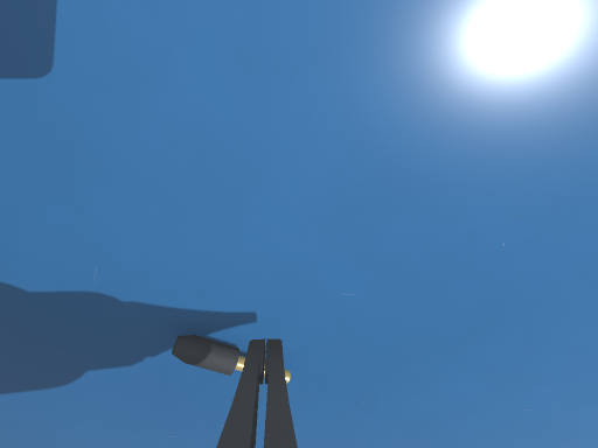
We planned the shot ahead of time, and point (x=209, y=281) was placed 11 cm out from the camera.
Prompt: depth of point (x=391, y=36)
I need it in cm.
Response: 7.2 centimetres.

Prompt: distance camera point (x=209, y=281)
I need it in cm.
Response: 11 centimetres.

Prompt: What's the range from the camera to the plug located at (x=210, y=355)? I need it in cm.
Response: 11.8 centimetres.

